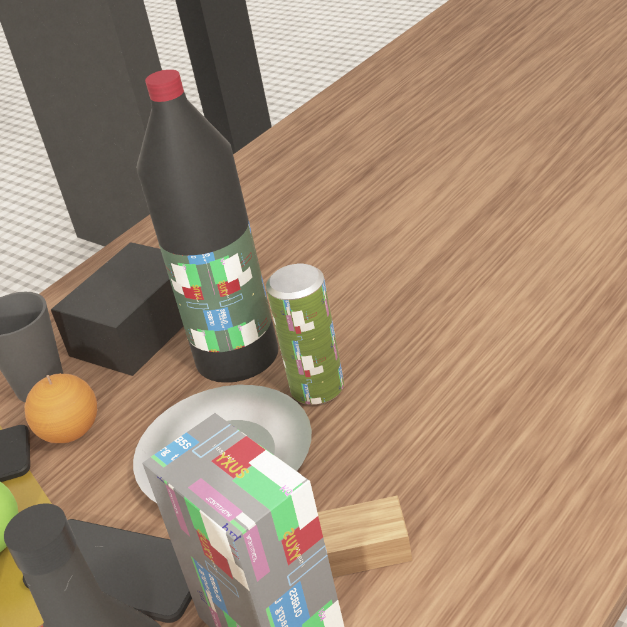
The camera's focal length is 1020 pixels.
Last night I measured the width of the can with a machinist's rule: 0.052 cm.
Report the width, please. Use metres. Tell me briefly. That 0.052 cm doesn't fit this picture. I'd estimate 0.052m.
